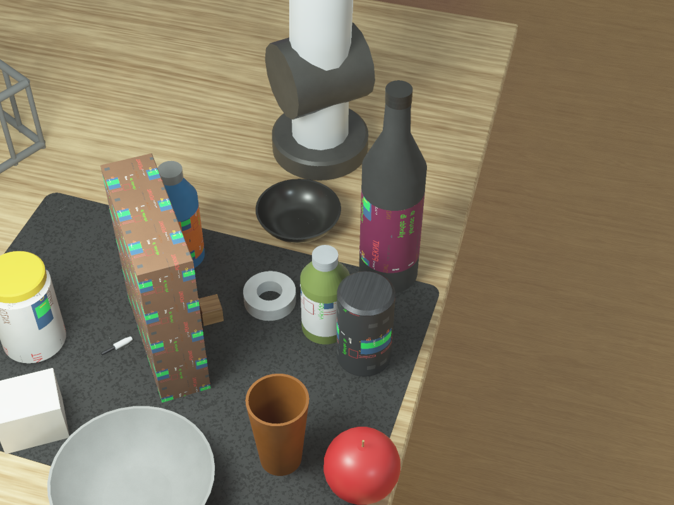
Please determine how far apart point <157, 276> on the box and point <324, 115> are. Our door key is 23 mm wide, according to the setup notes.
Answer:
444 mm.
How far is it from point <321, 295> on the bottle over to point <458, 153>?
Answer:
407 mm.
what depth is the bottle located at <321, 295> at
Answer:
1268 mm.
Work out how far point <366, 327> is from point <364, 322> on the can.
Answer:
8 mm.
